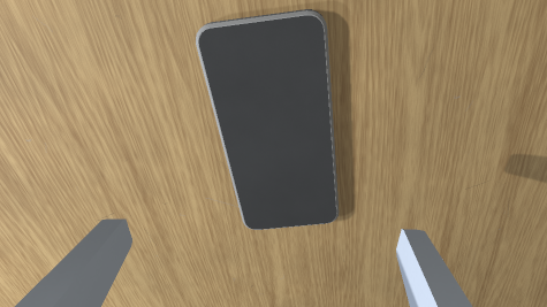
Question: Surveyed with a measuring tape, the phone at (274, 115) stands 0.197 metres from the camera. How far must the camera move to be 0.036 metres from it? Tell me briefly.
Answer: Going by the figure you gave, it's 0.161 metres.

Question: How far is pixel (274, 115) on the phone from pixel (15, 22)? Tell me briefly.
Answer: Straight line: 0.147 metres.

